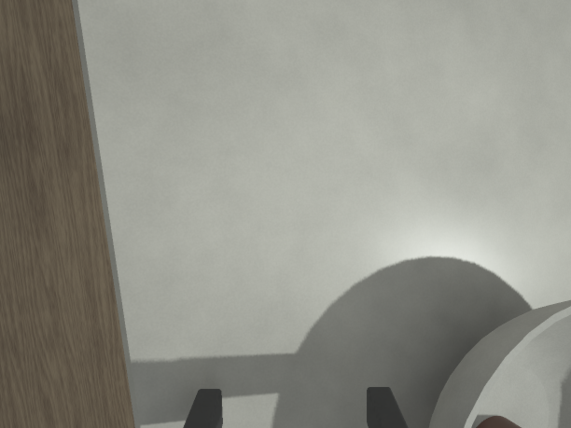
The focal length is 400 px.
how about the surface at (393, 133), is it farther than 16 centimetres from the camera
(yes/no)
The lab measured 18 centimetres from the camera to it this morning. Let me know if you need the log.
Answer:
yes
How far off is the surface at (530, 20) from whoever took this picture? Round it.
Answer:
20 centimetres
